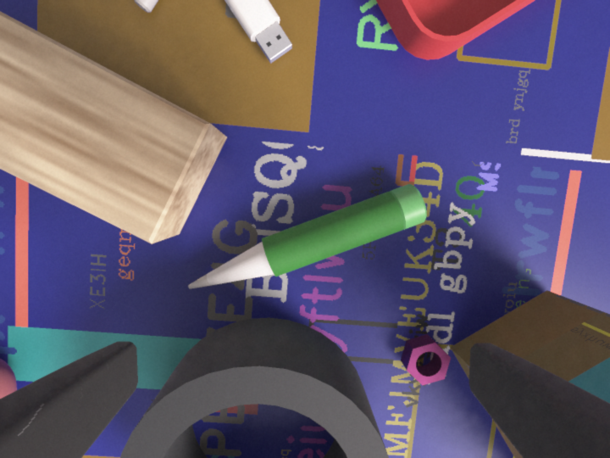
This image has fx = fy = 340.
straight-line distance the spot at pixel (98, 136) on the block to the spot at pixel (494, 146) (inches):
6.8
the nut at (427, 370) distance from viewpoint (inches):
6.7
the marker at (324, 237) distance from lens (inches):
5.8
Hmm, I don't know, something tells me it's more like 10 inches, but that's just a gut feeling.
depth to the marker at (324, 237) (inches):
5.8
